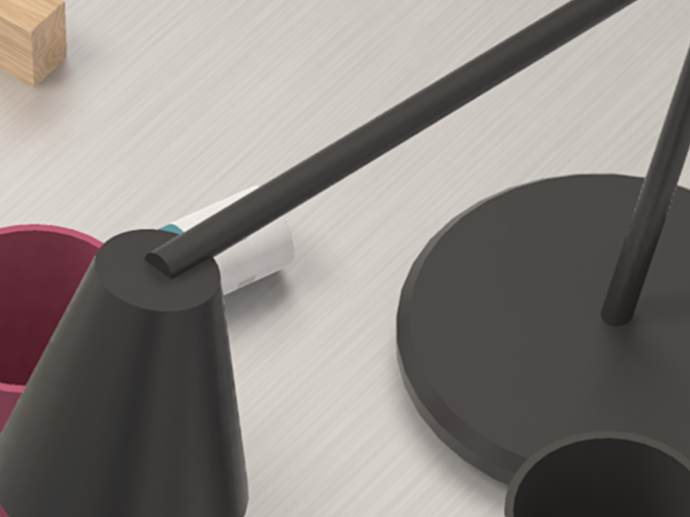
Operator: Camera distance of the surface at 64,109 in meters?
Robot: Around 1.84 m.
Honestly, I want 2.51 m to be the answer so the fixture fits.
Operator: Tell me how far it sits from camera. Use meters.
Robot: About 1.84 m from the camera.
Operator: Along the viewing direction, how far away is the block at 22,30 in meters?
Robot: Looks like 1.83 m.
